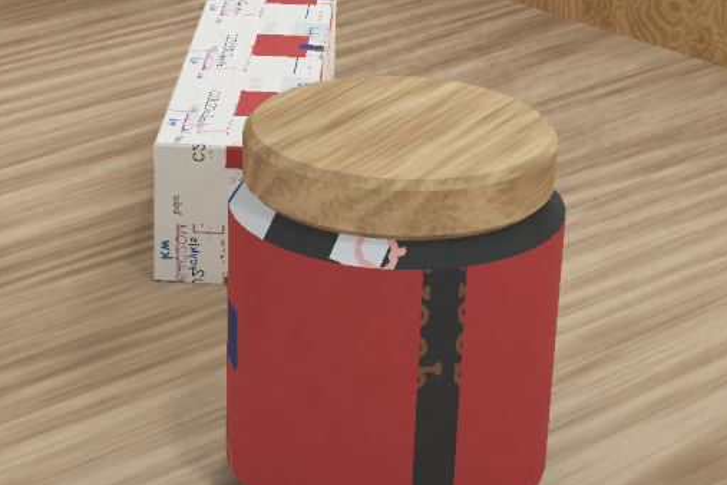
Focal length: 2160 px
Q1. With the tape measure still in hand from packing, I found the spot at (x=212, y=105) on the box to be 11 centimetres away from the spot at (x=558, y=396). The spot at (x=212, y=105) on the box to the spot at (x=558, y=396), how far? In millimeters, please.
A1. 110

